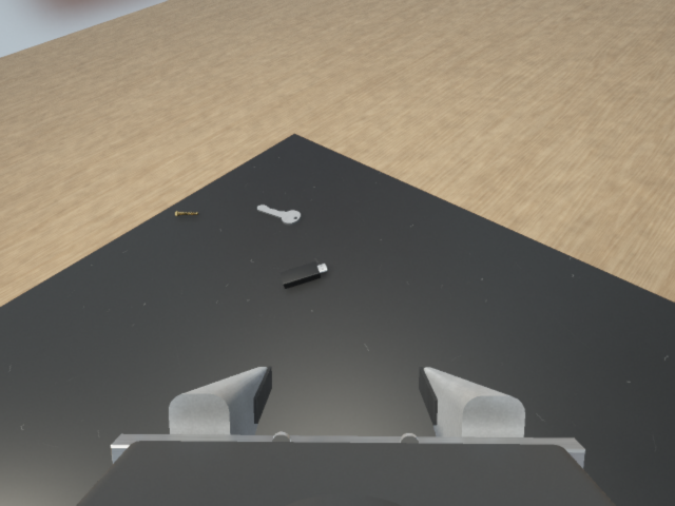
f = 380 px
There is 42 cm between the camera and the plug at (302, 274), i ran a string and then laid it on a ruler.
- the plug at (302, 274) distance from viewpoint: 42 cm
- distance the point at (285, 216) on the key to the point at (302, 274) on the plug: 11 cm
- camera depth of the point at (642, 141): 181 cm
